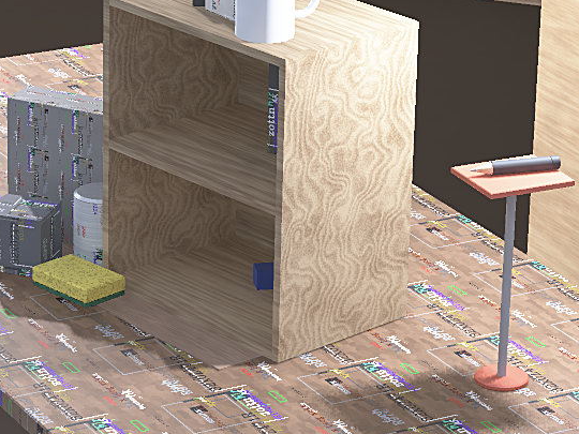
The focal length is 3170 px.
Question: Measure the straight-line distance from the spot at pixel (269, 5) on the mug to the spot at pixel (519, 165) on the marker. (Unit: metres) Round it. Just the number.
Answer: 0.4

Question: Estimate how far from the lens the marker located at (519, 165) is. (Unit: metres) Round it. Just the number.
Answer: 3.9

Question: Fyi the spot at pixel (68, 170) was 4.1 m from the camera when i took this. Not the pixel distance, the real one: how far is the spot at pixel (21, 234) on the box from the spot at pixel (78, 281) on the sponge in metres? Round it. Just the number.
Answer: 0.1

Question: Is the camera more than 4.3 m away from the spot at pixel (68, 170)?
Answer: no

